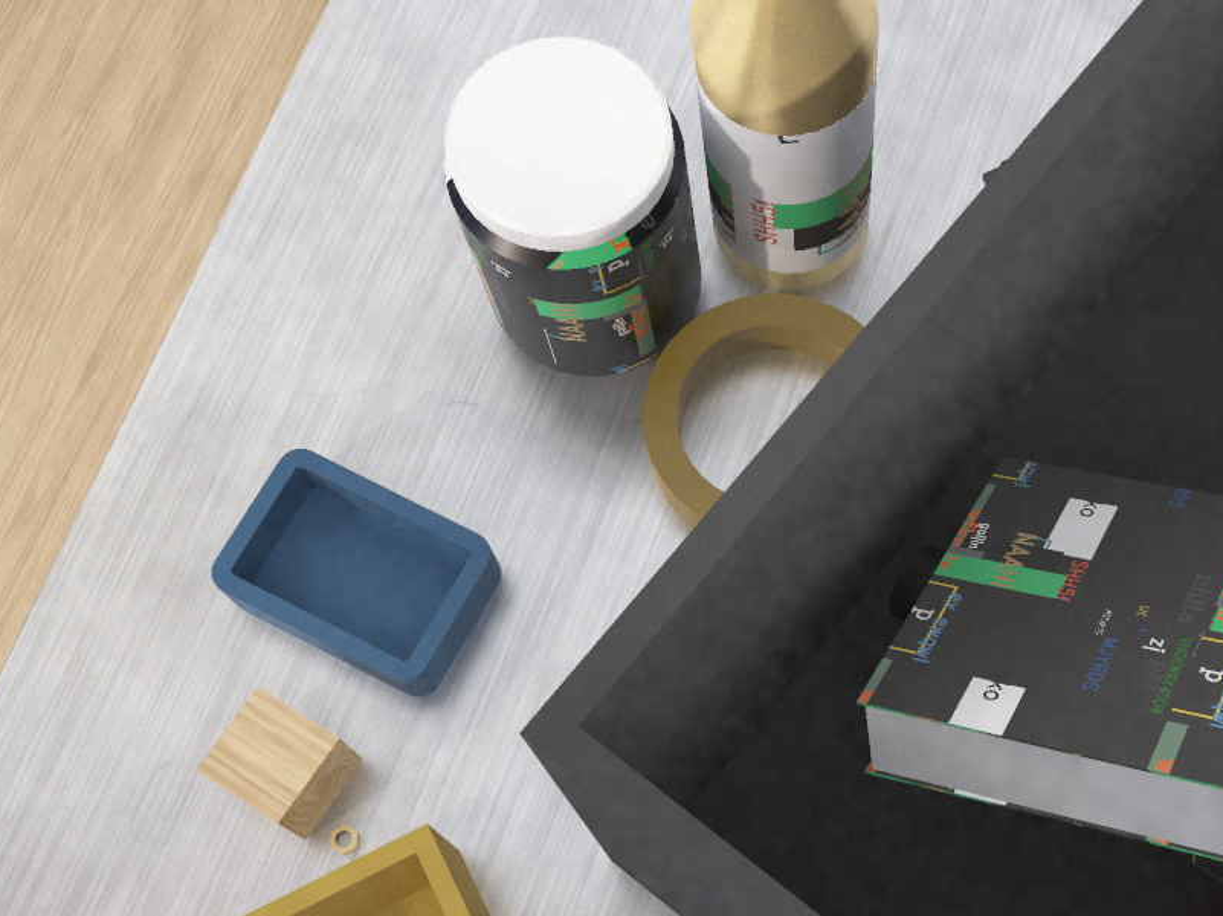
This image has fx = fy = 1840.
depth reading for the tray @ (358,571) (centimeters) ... 71.5
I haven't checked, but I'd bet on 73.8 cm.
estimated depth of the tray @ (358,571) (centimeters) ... 71.5
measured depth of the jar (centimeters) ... 63.4
